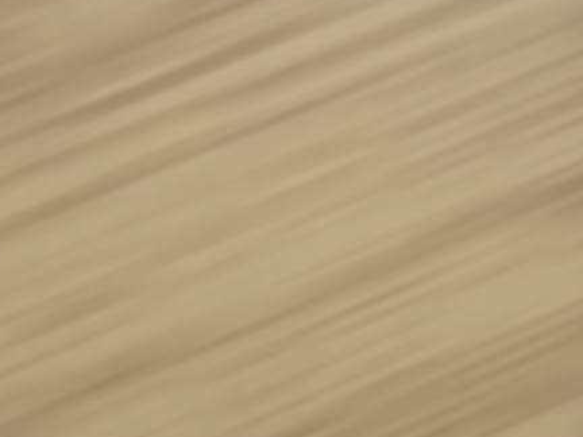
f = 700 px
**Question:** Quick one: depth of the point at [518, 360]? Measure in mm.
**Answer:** Around 138 mm.

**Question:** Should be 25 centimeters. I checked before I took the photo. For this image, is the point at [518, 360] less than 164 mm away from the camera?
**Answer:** No.

